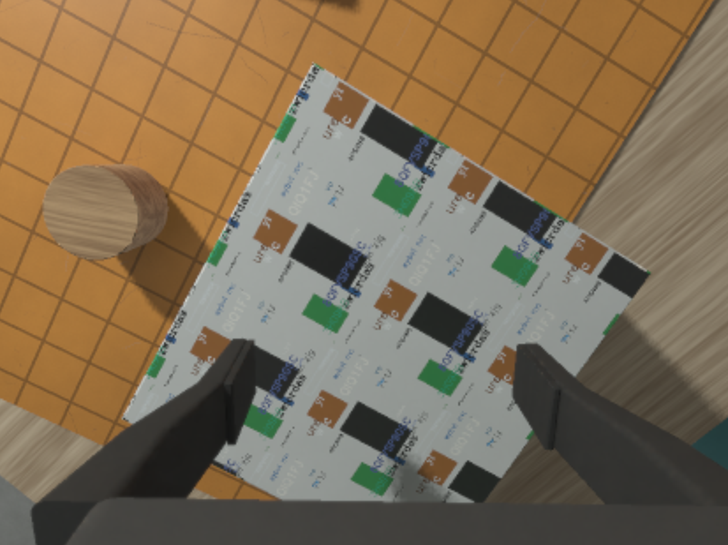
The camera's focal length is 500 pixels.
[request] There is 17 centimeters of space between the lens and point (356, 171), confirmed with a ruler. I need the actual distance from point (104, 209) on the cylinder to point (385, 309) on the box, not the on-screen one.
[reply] Measured in 3D, the distance from point (104, 209) on the cylinder to point (385, 309) on the box is 14.1 centimeters.
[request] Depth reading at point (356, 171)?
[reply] The distance from the camera to point (356, 171) is 17 centimeters.
